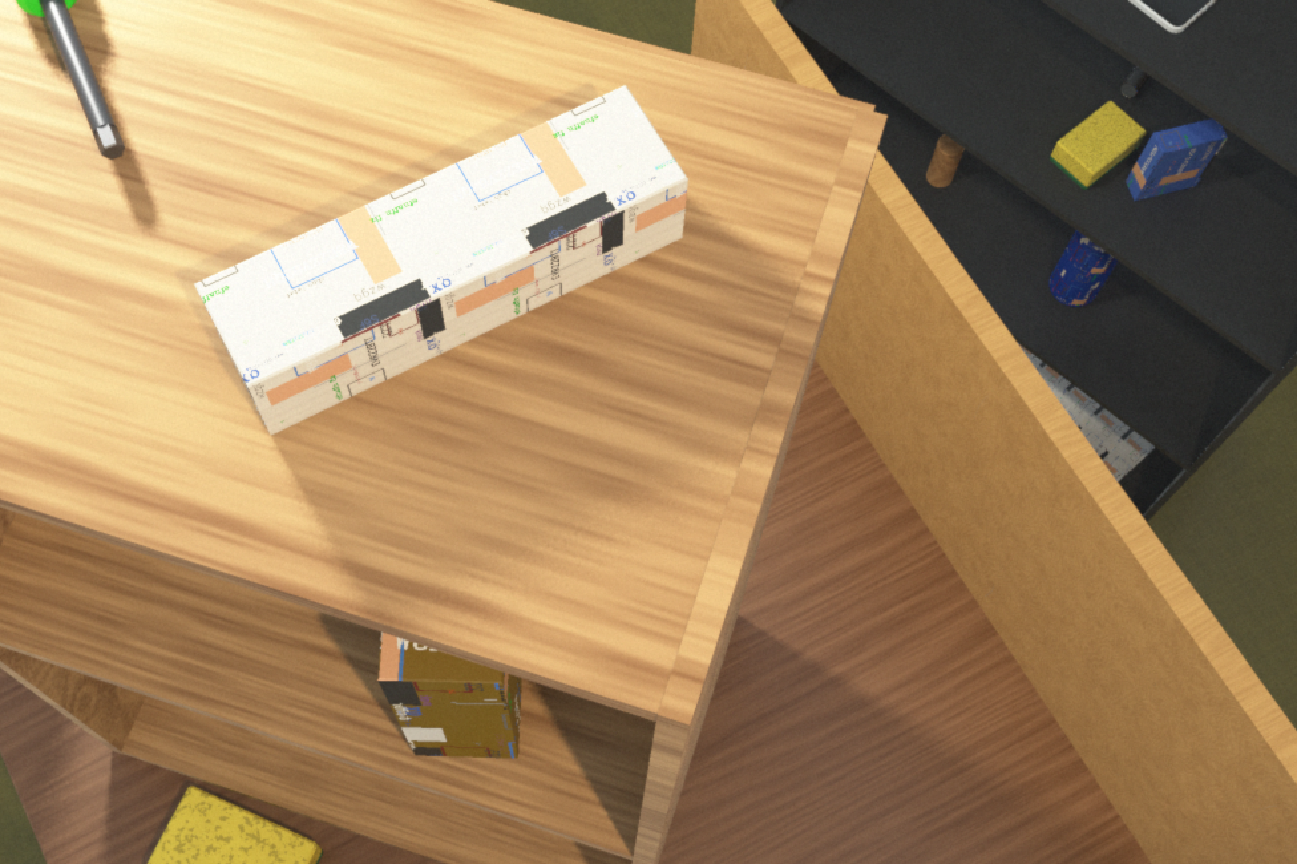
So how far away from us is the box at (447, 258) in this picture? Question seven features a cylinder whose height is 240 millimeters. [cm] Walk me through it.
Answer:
True size: about 17.6 cm
Endpoints: (232, 360), (668, 150)
Apparent size = sqrt((668 - 232)^2 + (360 - 150)^2) = 484 px
Focal length: about 1480 px
Distance = focal length * true size / apparent size = 1480 * 17.6 / 484 = 53.8 cm
